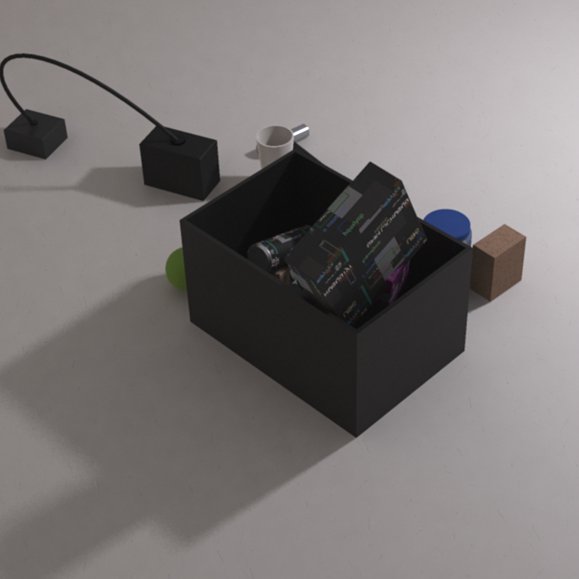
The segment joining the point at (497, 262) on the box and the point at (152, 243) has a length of 0.62 meters.
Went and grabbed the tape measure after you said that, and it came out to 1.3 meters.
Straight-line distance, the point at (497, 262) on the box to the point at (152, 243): 1.3 meters.
